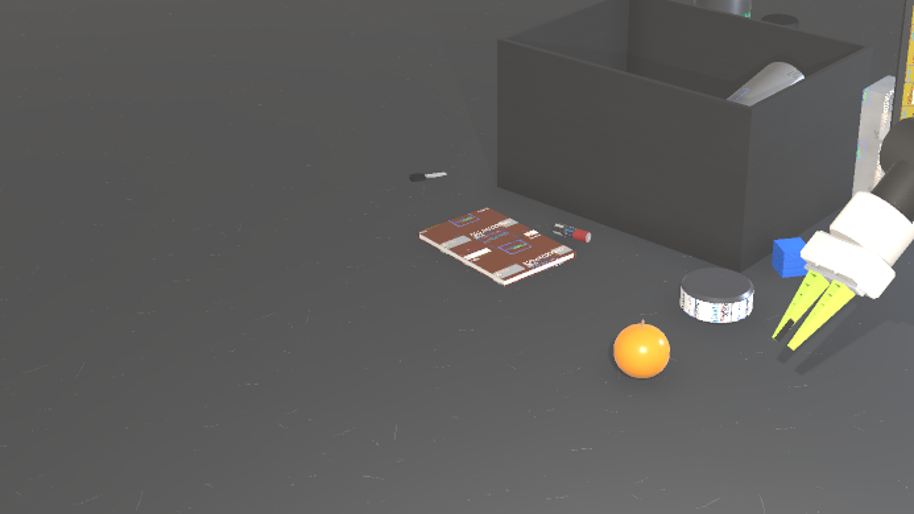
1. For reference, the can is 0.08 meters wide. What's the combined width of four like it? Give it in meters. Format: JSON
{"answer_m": 0.32}
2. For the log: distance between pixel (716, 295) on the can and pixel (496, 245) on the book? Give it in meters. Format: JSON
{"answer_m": 0.31}
